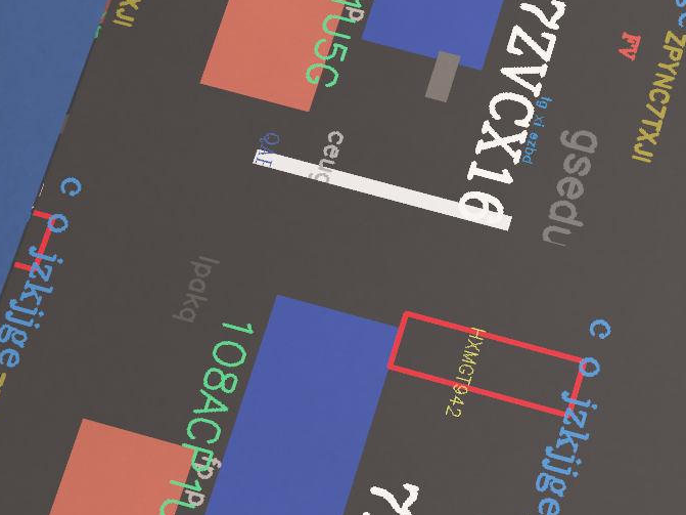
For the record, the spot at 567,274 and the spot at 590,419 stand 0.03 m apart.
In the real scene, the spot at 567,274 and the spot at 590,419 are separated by 0.03 m, point to point.
